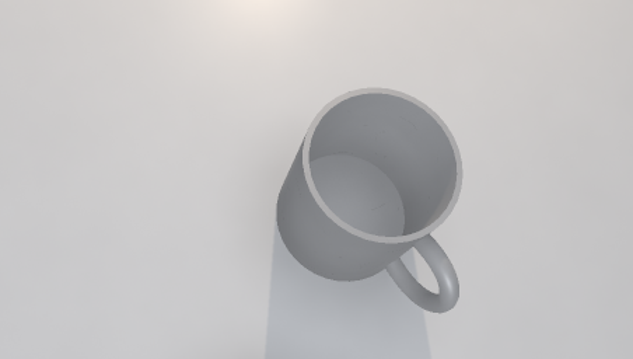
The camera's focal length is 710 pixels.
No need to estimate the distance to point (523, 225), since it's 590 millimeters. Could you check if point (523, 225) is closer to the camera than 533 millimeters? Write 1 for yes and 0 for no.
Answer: 0
